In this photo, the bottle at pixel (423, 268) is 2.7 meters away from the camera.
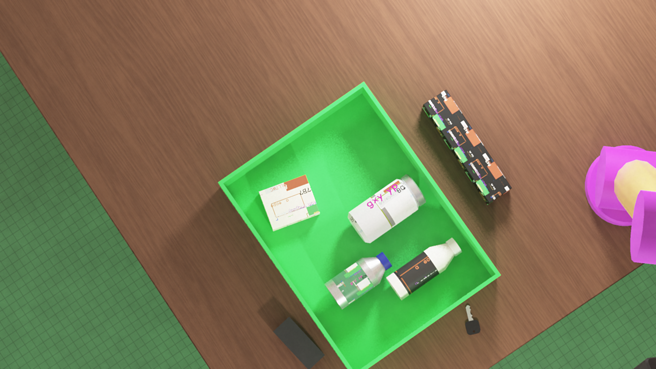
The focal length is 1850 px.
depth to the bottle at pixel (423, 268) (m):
2.7
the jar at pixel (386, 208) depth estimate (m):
2.7
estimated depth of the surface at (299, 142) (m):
2.8
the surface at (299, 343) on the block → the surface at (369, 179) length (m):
0.3
